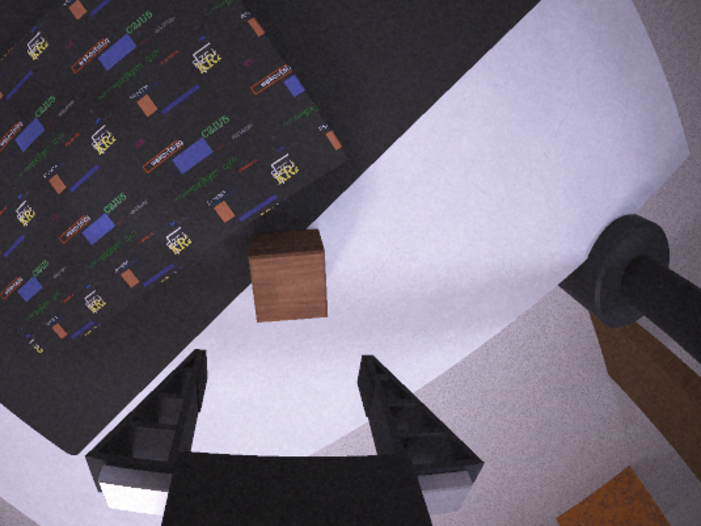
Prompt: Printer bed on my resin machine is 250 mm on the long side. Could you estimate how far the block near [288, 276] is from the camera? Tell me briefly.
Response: The block near [288, 276] sits 214 mm from the camera.

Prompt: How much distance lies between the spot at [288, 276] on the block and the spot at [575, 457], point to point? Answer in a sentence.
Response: The direct distance between the spot at [288, 276] on the block and the spot at [575, 457] works out to 2282 mm.

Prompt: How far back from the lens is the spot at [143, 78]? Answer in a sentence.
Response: The camera sees the spot at [143, 78] at a depth of 179 mm.

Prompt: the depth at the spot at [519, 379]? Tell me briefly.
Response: The spot at [519, 379] is at a depth of 1528 mm.

